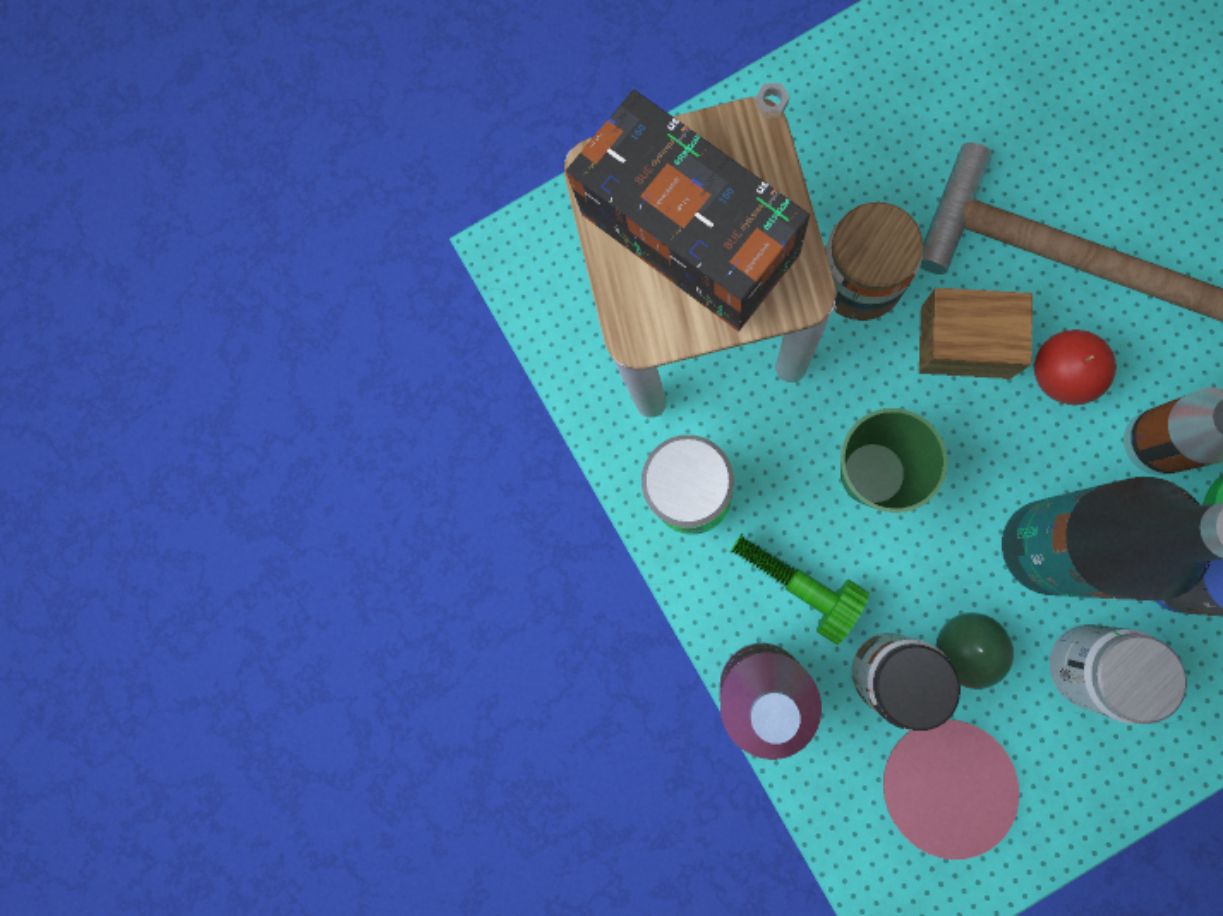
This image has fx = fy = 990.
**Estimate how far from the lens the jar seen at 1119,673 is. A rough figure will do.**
27 inches

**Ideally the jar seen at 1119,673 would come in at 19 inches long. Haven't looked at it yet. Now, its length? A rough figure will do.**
4 inches

